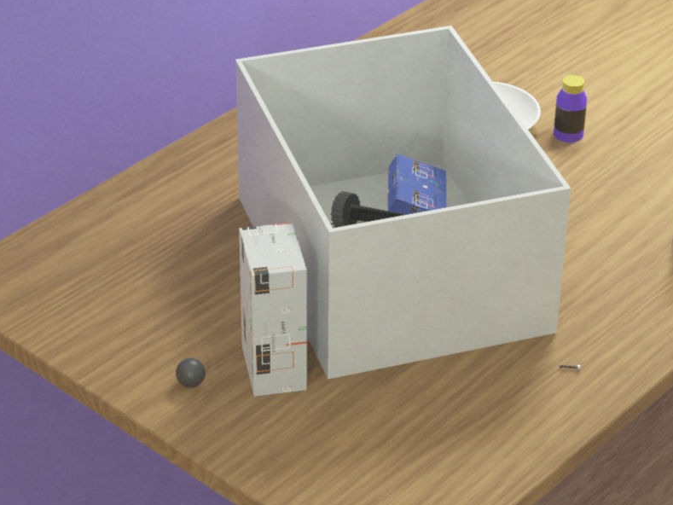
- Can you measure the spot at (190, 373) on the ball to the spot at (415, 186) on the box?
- Around 0.42 metres.
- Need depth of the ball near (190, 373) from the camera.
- Around 2.29 metres.
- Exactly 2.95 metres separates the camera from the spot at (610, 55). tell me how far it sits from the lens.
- 2.95 metres.
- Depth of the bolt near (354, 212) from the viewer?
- Around 2.46 metres.
